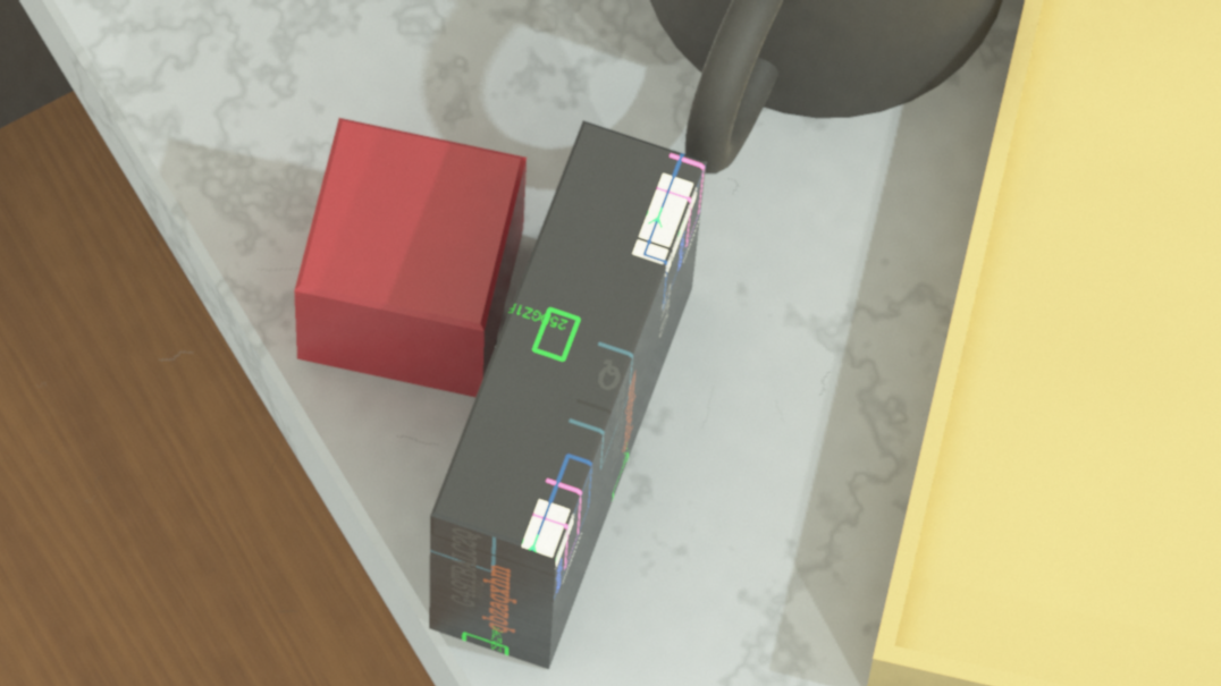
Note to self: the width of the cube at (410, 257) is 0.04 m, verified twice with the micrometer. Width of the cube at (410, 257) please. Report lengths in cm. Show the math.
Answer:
Real size = 4.0 cm (from the question)
There's nothing to calculate: the width is 4.0 cm.
